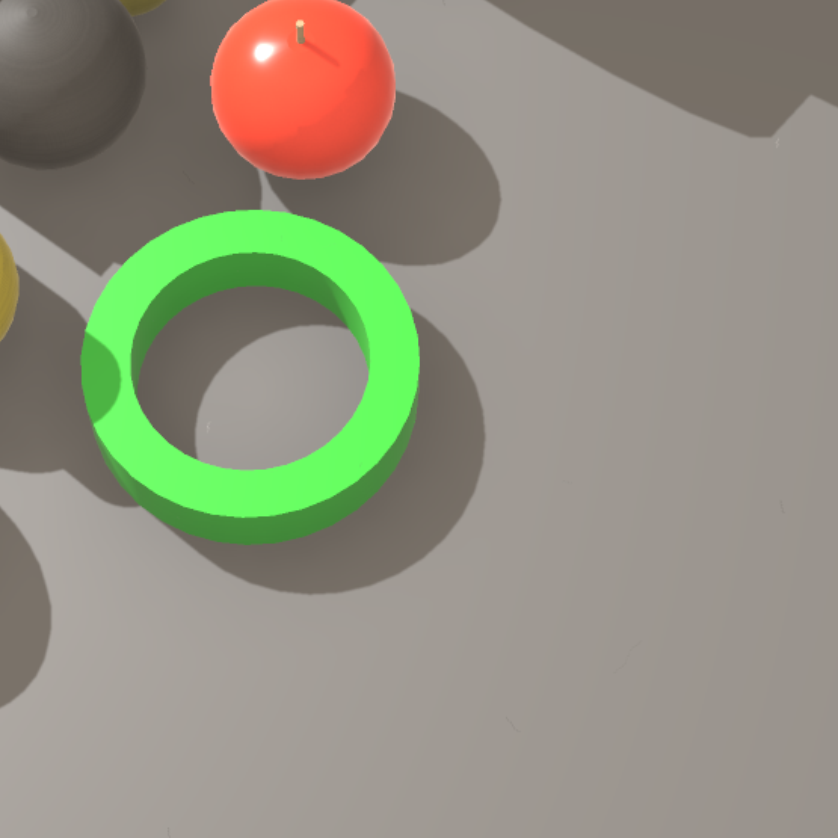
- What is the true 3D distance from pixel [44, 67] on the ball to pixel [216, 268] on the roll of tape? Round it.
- From pixel [44, 67] on the ball to pixel [216, 268] on the roll of tape it is 3 in.
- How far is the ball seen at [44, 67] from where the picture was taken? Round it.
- The camera sees the ball seen at [44, 67] at a depth of 29 in.
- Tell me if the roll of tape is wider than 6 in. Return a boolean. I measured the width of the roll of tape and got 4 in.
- false
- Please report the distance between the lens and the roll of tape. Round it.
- The camera sees the roll of tape at a depth of 29 in.
